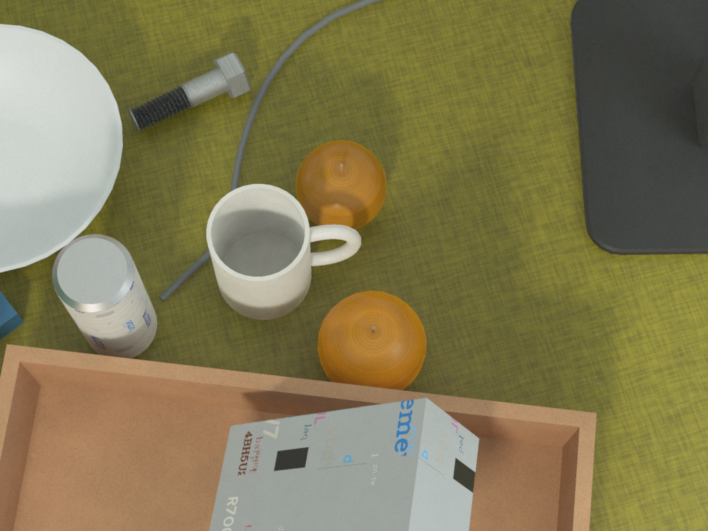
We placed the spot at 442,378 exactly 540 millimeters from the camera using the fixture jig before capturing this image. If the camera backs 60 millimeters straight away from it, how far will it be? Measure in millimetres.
600 millimeters.
